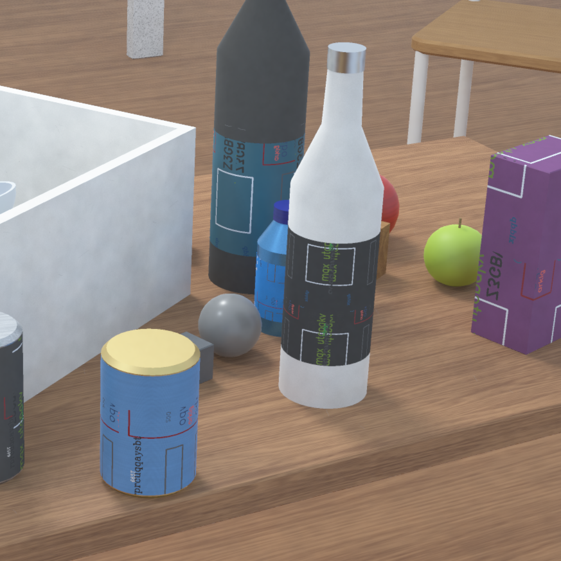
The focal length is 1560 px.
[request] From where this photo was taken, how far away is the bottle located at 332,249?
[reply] 4.1 feet
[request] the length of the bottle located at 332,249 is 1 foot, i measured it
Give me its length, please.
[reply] 1 foot
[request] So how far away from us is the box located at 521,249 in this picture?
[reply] 4.5 feet
